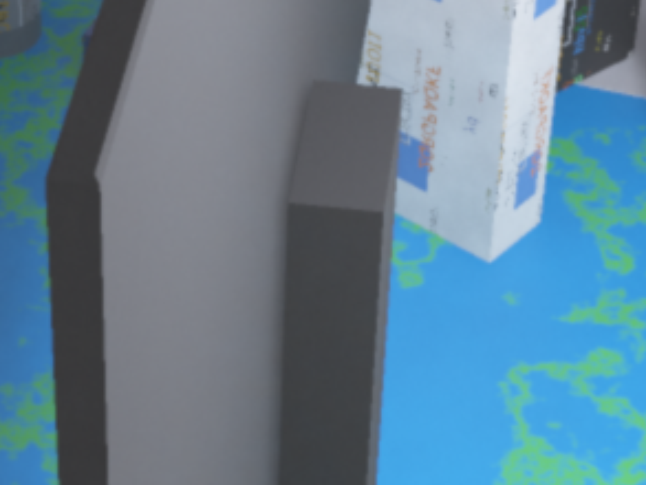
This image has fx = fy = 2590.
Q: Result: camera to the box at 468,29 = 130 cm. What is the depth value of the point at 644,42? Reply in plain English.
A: Depth: 153.7 cm.
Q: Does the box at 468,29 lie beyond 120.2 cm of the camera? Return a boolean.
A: true
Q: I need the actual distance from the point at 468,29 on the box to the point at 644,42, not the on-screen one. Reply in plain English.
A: 26.5 cm
